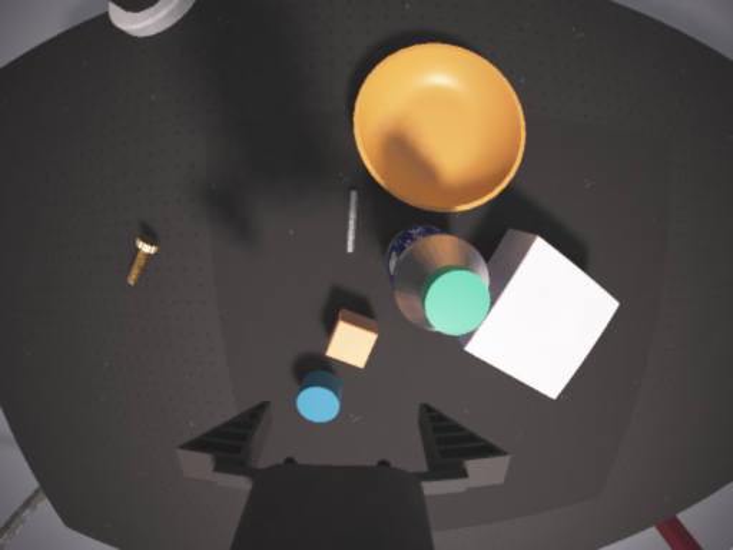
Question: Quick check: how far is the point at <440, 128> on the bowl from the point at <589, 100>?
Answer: 138 millimetres

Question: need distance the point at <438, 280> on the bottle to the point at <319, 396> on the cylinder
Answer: 150 millimetres

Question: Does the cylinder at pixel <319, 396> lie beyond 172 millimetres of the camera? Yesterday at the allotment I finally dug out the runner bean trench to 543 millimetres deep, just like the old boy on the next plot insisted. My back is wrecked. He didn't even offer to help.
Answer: yes

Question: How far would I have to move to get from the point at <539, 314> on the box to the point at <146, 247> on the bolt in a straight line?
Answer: 289 millimetres

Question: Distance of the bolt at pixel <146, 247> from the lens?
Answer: 238 millimetres

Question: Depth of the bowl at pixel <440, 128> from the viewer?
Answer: 234 millimetres

